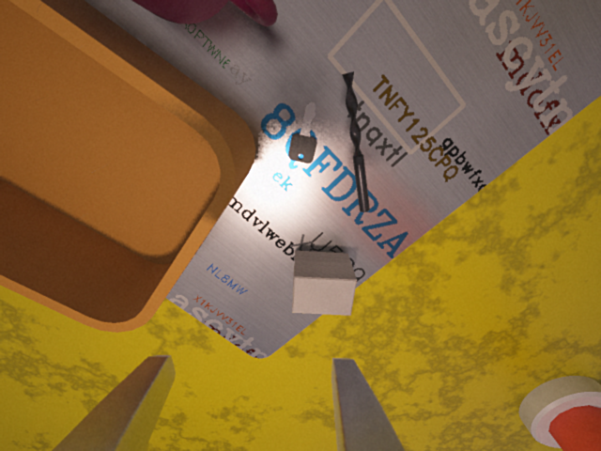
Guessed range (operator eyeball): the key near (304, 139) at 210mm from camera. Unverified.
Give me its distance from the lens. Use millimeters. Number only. 207
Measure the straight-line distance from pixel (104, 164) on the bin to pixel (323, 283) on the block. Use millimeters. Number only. 184
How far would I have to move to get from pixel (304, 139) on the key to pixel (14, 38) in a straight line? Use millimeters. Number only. 194
